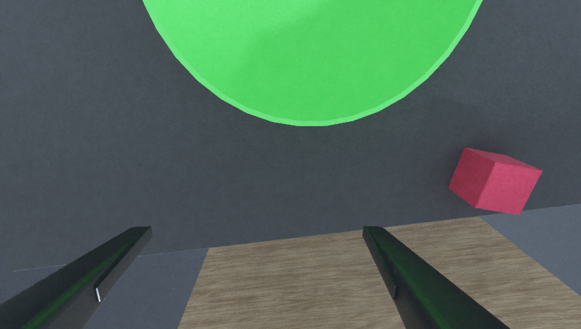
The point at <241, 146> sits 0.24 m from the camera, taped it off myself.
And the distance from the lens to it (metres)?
0.24 m

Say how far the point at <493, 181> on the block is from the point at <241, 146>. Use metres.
0.199 m

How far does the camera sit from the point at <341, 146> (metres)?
0.243 m

